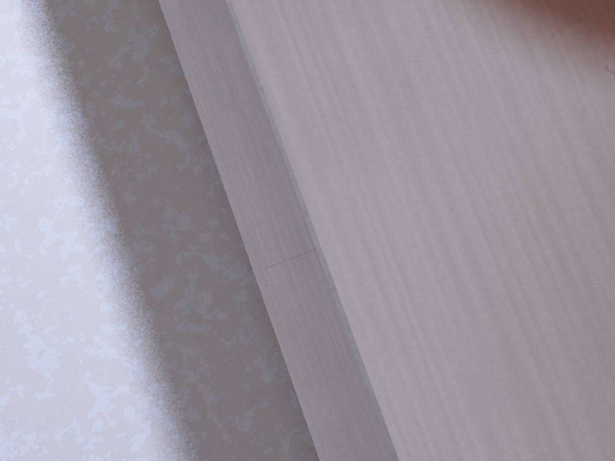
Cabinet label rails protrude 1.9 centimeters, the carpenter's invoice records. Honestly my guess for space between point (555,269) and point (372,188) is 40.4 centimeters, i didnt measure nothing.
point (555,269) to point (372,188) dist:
3.2 centimeters
